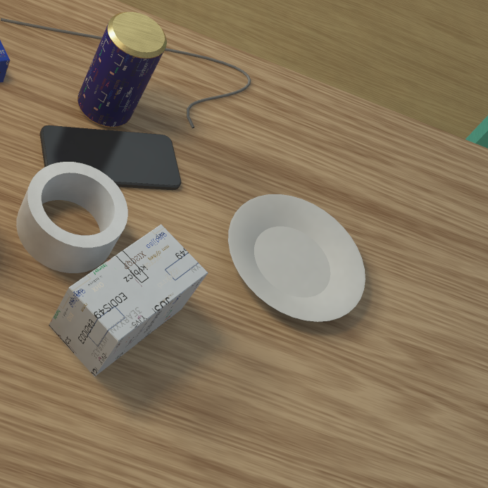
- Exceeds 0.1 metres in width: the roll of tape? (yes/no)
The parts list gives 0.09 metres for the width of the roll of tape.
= no
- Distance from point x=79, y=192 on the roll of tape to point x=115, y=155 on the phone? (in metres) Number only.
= 0.07
